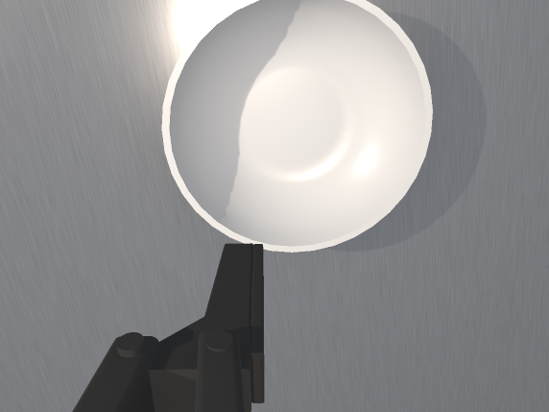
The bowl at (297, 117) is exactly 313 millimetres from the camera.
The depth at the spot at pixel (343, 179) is 326 millimetres.
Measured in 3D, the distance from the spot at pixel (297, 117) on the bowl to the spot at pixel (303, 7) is 68 millimetres.
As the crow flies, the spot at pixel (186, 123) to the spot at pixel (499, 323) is 290 millimetres.
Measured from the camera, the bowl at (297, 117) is 313 millimetres away.
